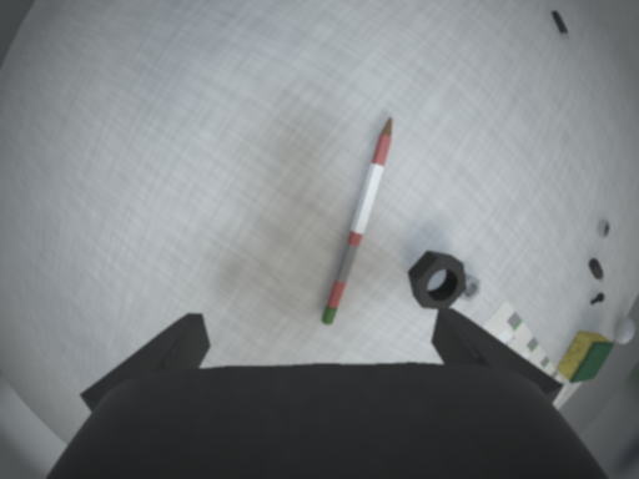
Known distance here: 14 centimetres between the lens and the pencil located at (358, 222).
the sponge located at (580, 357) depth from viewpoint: 16.1 centimetres
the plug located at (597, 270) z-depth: 14.7 centimetres
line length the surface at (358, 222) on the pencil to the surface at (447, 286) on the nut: 7.3 centimetres
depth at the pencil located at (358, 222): 14 centimetres
